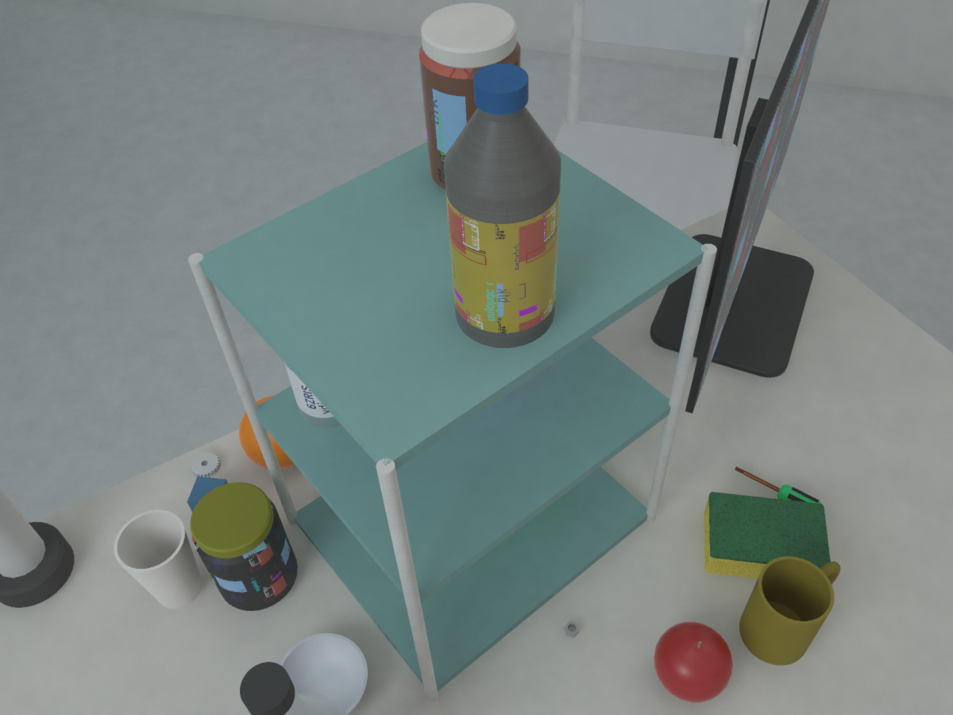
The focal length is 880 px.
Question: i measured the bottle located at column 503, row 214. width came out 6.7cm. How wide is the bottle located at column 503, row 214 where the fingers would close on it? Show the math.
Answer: Real size ≈ 6.7 cm (your figure)
So the width is 6.7 cm.
